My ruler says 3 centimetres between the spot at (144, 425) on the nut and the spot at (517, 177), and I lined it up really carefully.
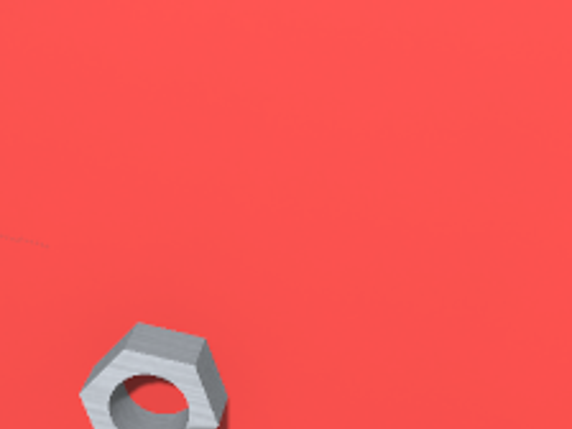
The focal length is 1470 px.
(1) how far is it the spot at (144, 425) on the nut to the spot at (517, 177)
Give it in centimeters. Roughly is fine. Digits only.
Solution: 3
